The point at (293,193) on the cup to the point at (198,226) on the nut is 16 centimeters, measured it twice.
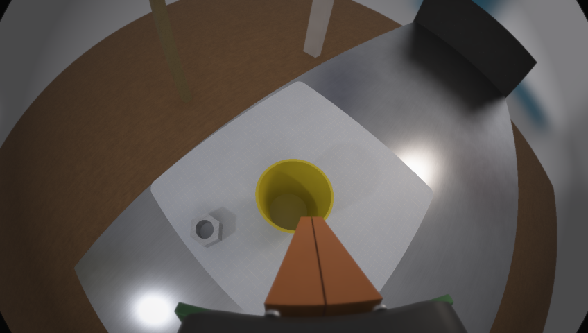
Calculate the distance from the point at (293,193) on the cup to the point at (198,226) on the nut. 16 centimeters
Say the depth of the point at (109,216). About 111 centimeters
